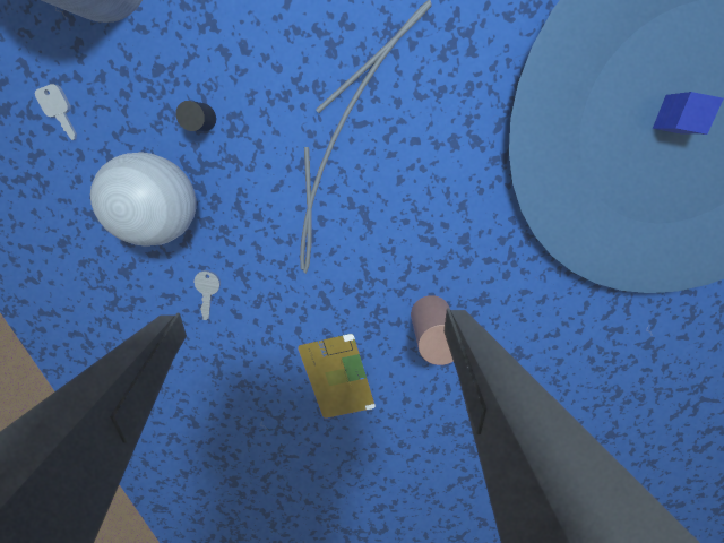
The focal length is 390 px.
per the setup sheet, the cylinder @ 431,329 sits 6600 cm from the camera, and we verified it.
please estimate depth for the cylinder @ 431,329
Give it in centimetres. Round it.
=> About 29 cm, going by the photo. Is 6600 cm a typo?
